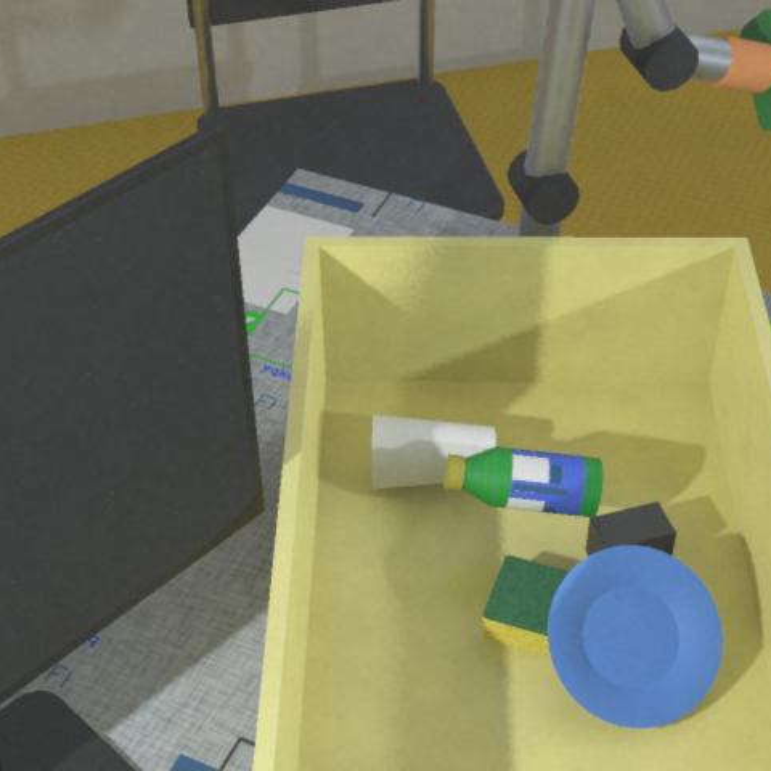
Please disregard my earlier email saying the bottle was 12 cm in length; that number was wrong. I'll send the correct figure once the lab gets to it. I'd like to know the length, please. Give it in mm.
Approximately 131 millimeters
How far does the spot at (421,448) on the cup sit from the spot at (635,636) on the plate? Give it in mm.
Approximately 254 millimeters
